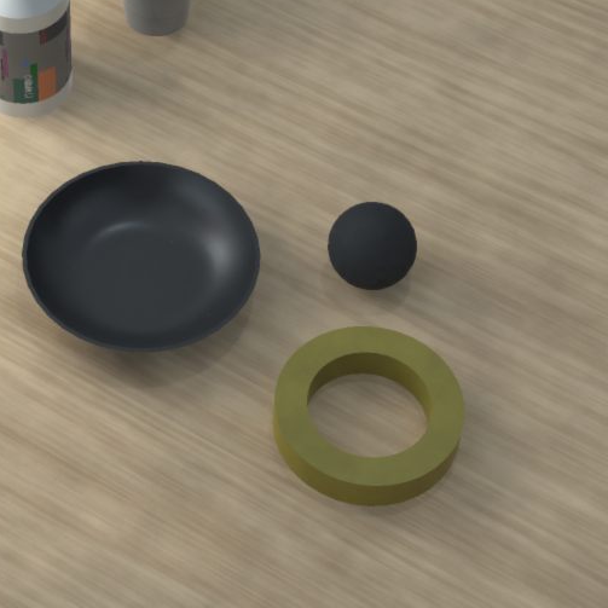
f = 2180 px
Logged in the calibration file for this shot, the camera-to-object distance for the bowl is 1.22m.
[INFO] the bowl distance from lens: 1.22m
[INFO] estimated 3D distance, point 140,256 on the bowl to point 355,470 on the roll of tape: 0.18m
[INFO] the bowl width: 0.13m
